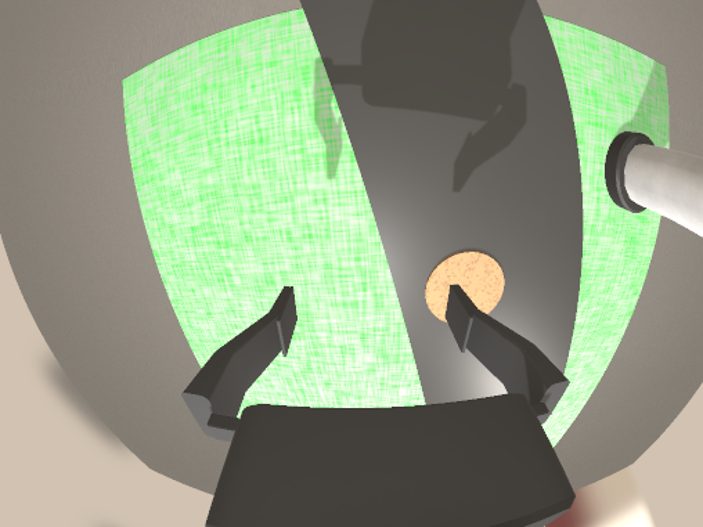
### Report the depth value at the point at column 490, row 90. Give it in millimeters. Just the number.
192

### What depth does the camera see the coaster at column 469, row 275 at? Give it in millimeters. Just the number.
264

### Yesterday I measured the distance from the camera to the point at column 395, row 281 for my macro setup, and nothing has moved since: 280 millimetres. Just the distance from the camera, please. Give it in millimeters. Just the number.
280

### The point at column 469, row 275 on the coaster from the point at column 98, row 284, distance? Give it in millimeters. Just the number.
2162

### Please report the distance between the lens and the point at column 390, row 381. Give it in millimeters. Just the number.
345

